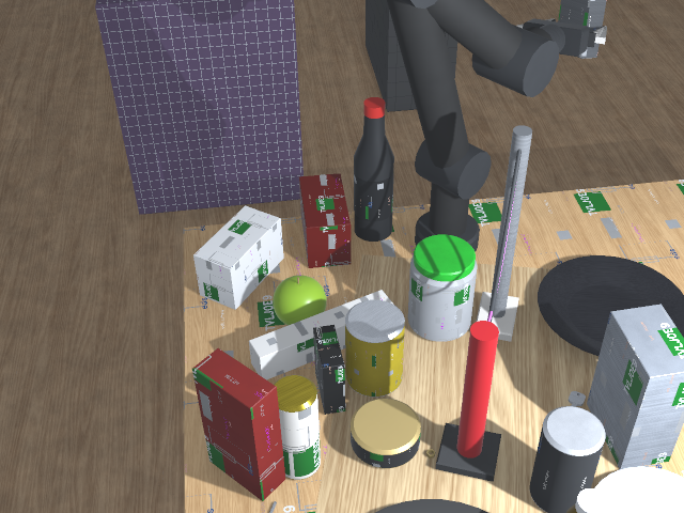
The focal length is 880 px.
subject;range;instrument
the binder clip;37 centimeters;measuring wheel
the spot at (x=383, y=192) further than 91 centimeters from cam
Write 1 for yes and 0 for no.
1
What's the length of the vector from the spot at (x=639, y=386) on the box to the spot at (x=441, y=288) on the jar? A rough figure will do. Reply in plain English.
Going straight from the spot at (x=639, y=386) on the box to the spot at (x=441, y=288) on the jar covers 28 centimeters.
